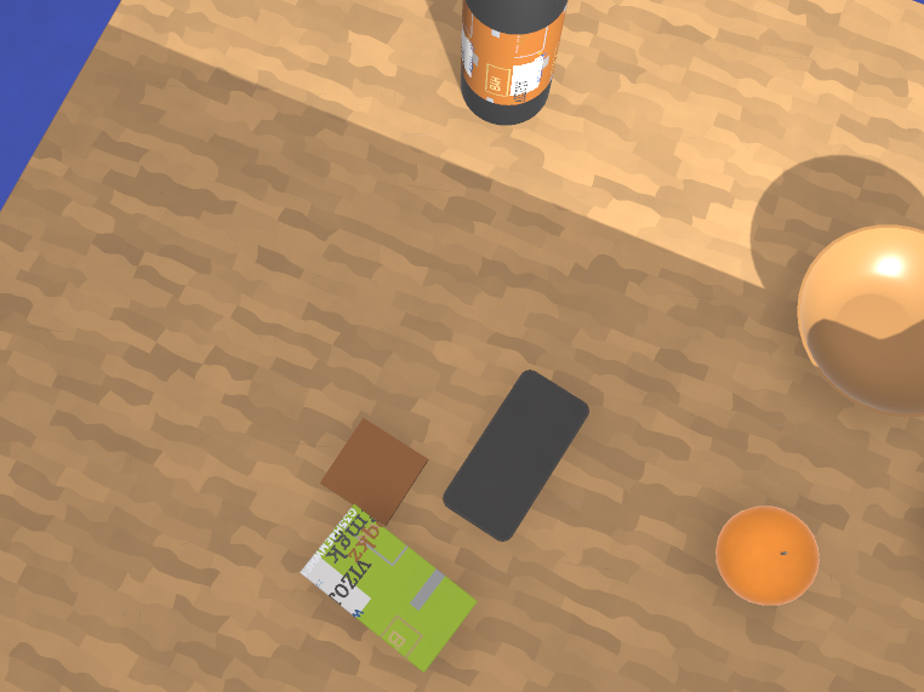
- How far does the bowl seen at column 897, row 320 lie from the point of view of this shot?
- approximately 87.9 cm
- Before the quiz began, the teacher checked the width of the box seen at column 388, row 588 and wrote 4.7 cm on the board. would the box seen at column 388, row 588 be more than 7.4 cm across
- no
